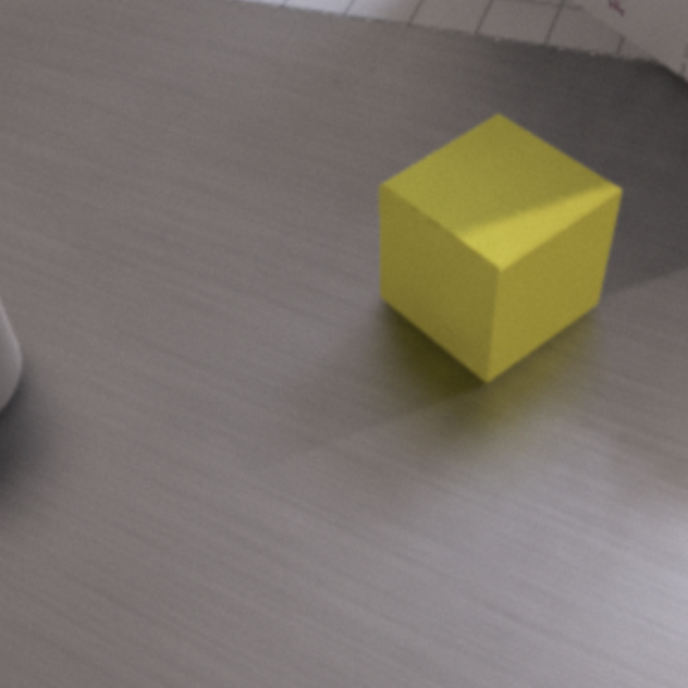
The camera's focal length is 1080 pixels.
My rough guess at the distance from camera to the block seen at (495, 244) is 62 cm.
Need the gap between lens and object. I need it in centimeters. approx. 18.6 cm
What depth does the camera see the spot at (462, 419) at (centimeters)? approx. 20 cm
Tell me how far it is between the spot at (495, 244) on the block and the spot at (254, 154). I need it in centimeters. approx. 8.6 cm
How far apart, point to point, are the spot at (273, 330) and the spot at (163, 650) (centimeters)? approx. 7.1 cm
